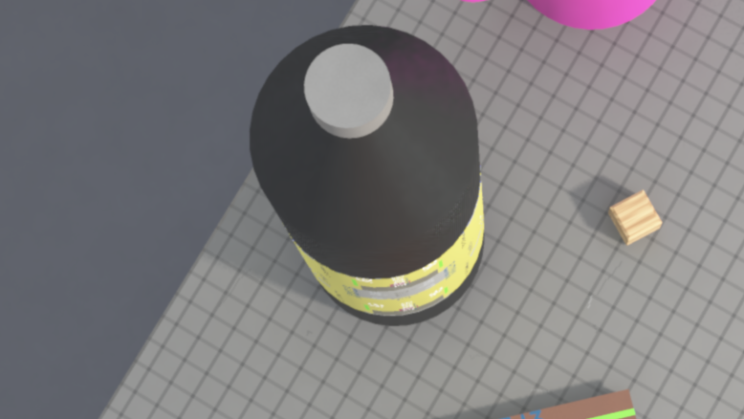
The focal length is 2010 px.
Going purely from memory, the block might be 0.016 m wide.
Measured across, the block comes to 0.019 m.
